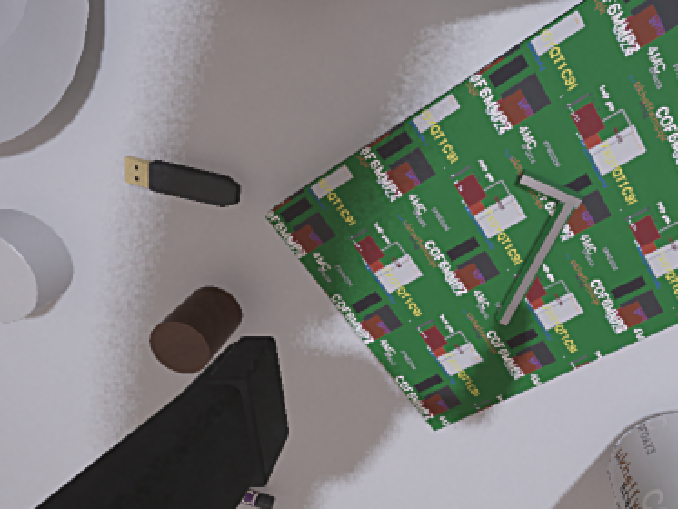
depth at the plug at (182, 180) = 10.2 inches
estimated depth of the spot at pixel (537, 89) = 7.7 inches
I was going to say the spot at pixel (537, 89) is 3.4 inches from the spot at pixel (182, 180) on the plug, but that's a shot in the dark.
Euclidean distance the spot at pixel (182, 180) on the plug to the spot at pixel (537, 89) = 6.3 inches
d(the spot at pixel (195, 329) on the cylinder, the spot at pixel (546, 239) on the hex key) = 6.4 inches
